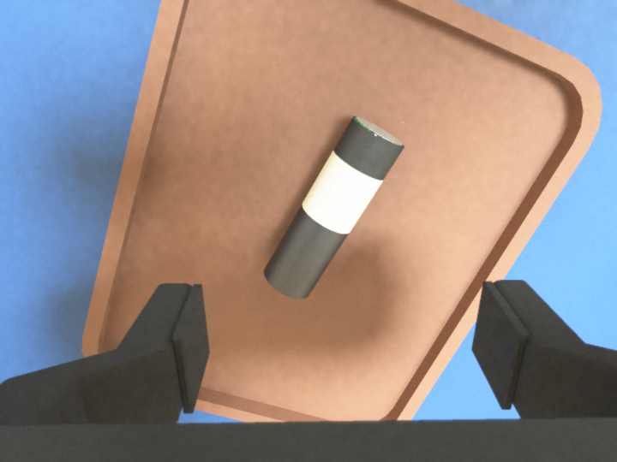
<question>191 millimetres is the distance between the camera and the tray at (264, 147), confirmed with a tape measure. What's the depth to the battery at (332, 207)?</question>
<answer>Approximately 179 millimetres</answer>
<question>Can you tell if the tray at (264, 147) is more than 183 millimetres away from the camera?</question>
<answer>Yes</answer>
